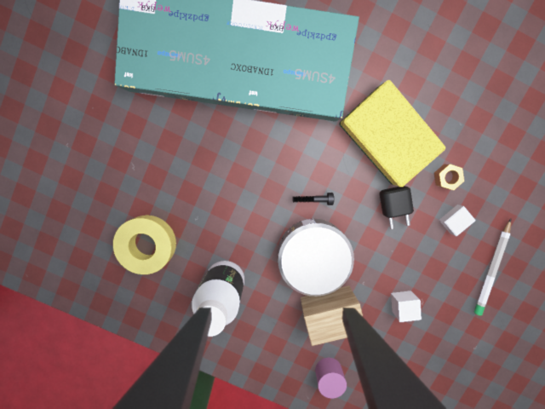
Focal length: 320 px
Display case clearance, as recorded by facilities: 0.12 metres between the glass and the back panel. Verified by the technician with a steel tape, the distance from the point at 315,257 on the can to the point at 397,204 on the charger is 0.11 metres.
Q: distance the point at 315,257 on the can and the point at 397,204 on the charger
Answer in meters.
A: 0.11
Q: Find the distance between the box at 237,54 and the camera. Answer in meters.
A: 0.32
